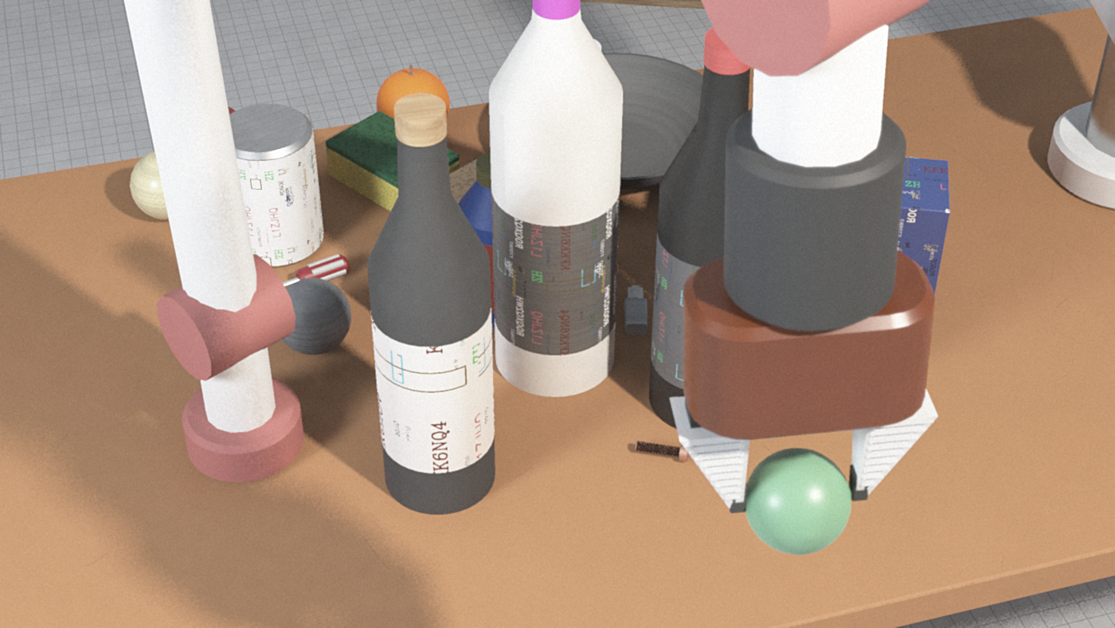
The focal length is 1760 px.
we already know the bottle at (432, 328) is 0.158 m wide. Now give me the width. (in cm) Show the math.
True size = 15.8 cm (as stated)
Answer: 15.8 cm
